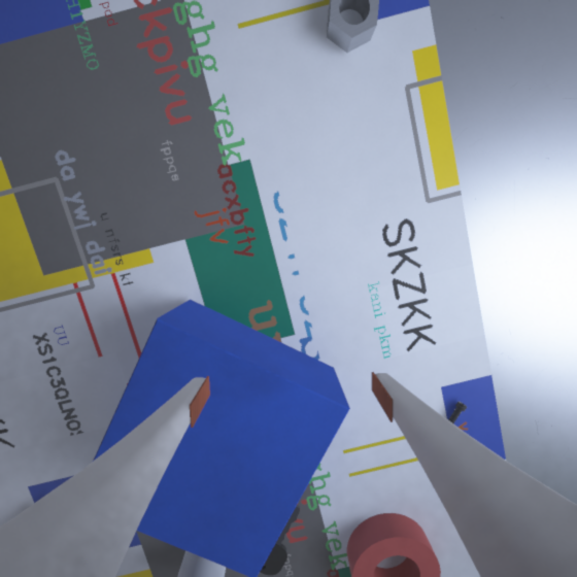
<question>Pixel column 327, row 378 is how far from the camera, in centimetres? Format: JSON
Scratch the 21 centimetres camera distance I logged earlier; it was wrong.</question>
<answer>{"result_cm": 18.2}</answer>
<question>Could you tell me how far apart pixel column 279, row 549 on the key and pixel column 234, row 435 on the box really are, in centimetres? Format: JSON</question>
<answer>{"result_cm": 13.4}</answer>
